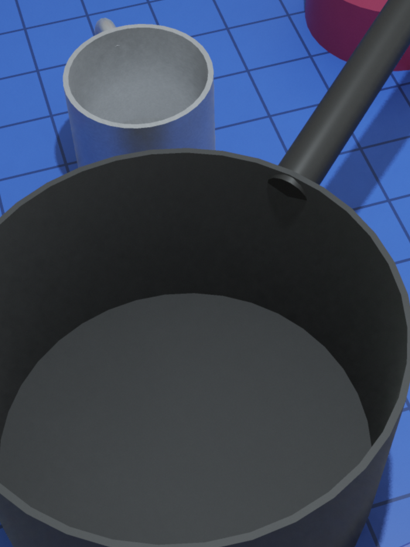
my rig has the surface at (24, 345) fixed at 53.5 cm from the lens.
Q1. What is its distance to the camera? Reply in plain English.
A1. The depth is 53.5 cm.

